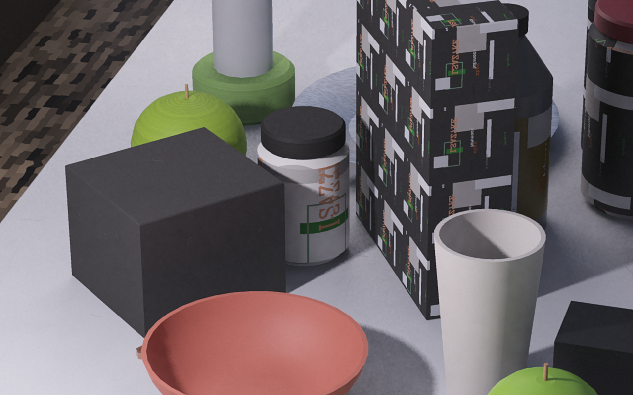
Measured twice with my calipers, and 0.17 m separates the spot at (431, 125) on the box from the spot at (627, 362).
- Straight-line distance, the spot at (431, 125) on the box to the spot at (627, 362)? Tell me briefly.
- I get 0.17 m.
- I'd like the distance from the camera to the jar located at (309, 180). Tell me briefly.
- The depth is 1.3 m.
